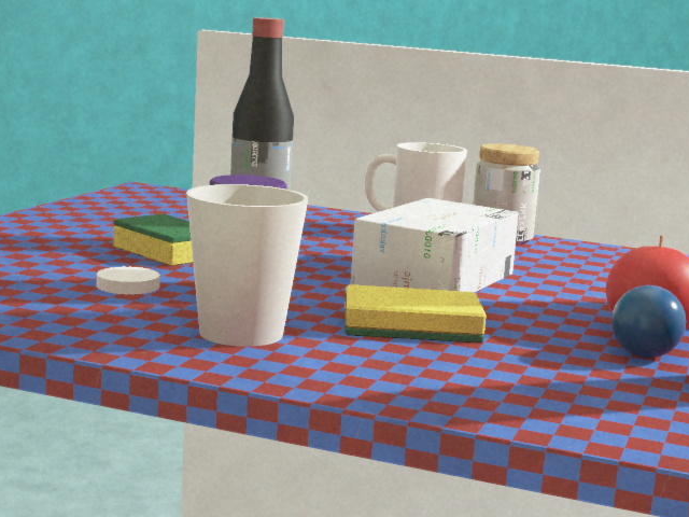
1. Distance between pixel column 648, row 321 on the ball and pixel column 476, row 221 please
246 mm
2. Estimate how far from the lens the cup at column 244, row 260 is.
889 mm
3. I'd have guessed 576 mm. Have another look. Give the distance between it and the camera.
889 mm
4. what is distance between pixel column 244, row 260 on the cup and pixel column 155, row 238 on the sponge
287 mm
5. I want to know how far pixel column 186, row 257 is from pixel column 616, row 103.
656 mm
